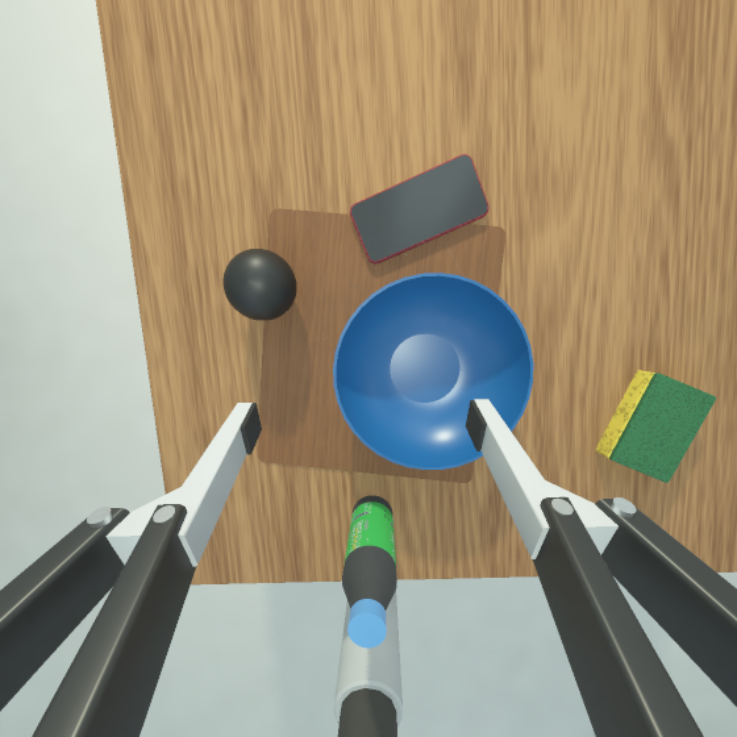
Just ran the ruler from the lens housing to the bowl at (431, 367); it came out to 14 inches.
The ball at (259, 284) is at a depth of 11.3 inches.
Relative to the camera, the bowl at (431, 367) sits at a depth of 14 inches.
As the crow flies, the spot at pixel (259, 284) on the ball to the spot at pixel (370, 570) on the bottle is 10.5 inches.
